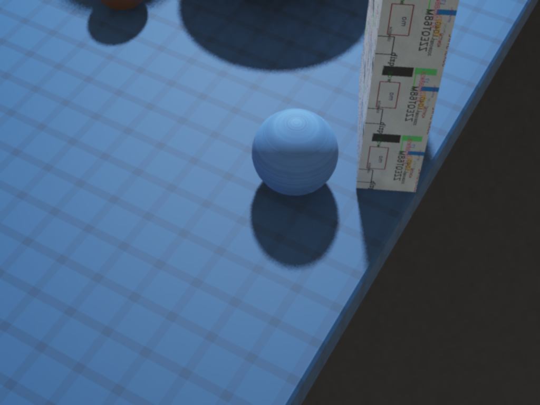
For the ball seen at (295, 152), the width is 51 mm.
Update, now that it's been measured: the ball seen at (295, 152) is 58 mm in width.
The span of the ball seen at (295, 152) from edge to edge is 58 mm.
